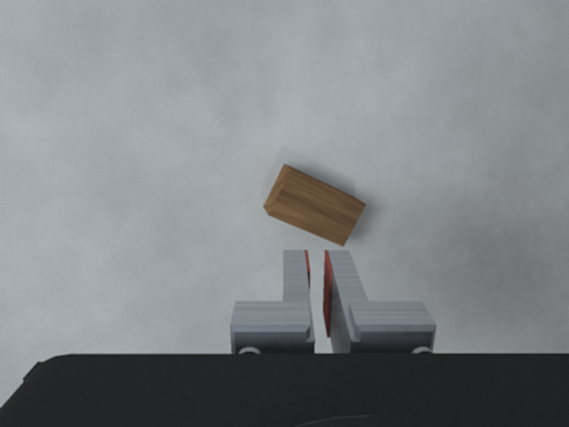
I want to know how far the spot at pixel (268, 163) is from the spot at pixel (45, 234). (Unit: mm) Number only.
115
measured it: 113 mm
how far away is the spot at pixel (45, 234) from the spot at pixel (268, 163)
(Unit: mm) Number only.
113
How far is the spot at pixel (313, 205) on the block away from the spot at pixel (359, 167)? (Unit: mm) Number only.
38
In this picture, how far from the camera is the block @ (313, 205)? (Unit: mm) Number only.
197
